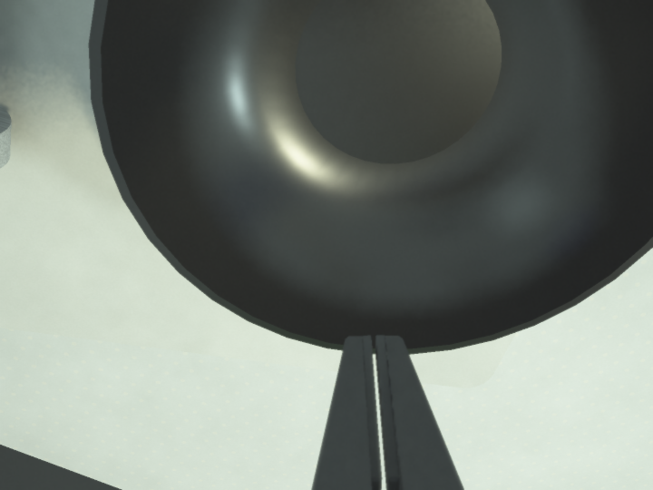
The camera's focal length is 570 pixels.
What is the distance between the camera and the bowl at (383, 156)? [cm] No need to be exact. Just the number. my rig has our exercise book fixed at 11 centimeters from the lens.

22

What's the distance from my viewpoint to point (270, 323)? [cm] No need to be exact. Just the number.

20

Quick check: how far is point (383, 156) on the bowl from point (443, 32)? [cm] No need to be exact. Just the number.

5

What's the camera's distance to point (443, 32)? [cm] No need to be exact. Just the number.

19

